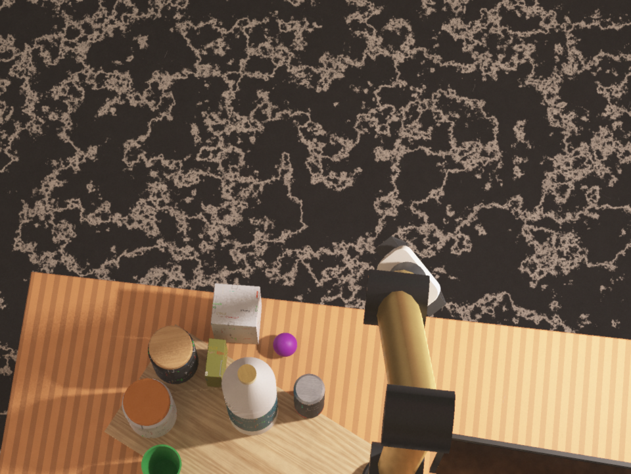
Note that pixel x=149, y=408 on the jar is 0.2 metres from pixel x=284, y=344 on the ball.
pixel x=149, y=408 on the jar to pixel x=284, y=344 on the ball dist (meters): 0.2
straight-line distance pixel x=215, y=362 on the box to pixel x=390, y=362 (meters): 0.5
